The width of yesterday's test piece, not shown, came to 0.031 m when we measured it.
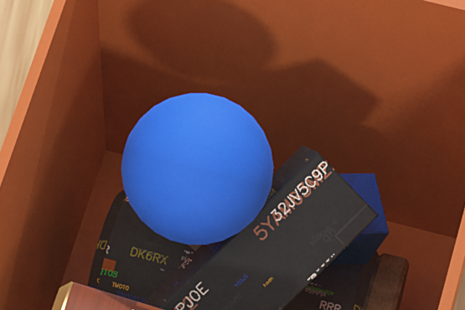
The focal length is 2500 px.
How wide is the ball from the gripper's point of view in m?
0.07 m

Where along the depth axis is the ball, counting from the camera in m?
1.07 m

